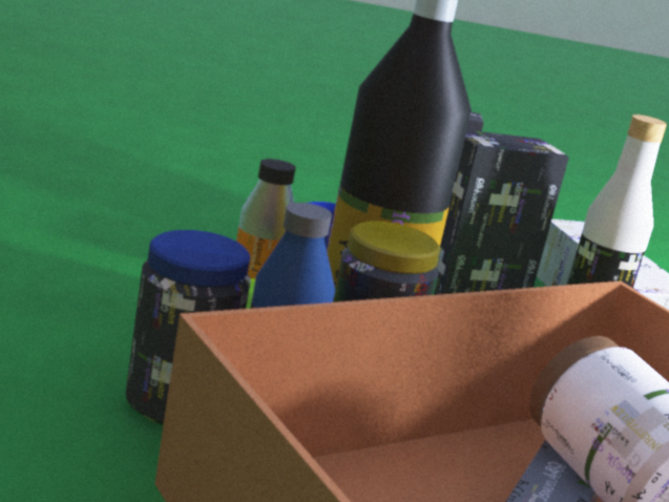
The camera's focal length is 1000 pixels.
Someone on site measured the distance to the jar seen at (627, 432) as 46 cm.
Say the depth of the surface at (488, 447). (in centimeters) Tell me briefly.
Depth: 56.9 cm.
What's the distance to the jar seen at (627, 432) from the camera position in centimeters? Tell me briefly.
Depth: 46 cm.
